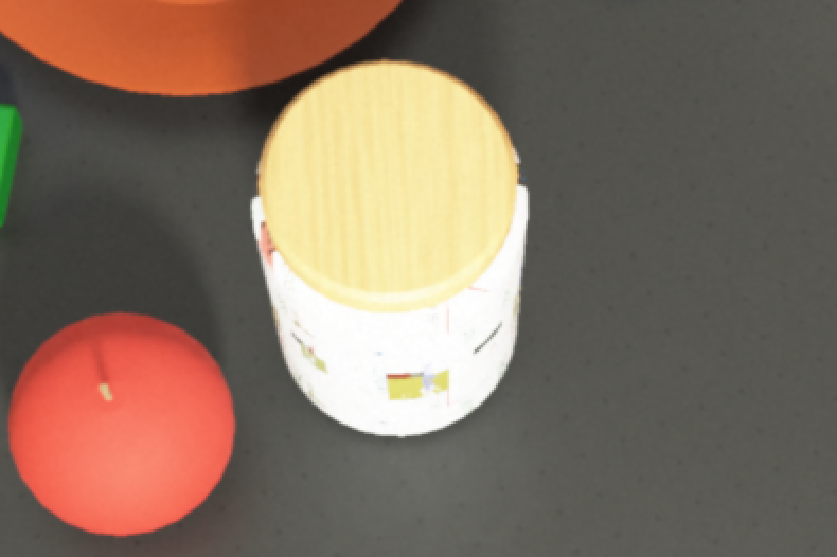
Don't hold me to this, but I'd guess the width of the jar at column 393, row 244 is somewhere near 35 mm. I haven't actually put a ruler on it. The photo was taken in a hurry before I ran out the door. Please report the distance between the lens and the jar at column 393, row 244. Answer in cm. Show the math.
Physical span ≈ 7.4 cm
Opposite edges: (259, 247), (522, 247)
Span in pixels = 522 − 259 = 263 px
Focal length ≈ 2440 px
Depth = focal length × physical span / span in pixels = 2440 × 7.4 / 263 = 68.7 cm
